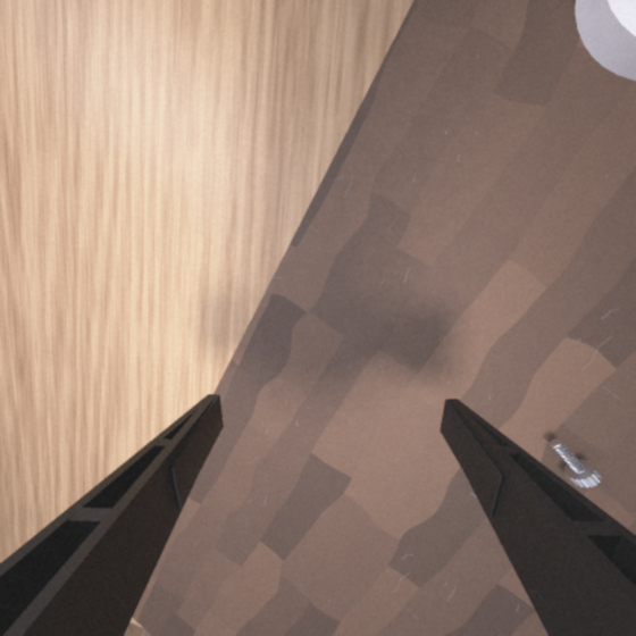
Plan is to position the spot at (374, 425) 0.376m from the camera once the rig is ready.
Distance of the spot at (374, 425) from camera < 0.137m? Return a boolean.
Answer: false
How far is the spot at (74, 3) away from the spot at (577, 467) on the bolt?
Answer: Approximately 0.457m.
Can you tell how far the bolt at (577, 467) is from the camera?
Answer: It's 0.147m away.
